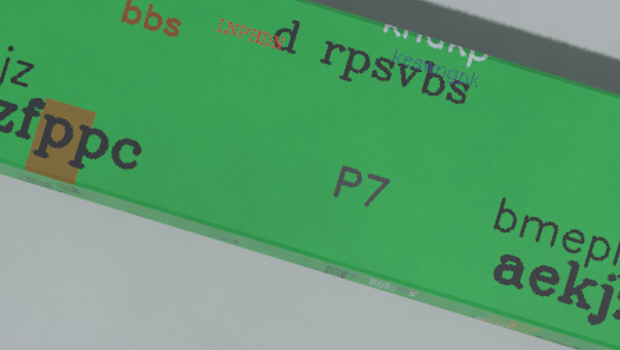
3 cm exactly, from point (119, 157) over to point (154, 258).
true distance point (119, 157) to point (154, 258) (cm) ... 3
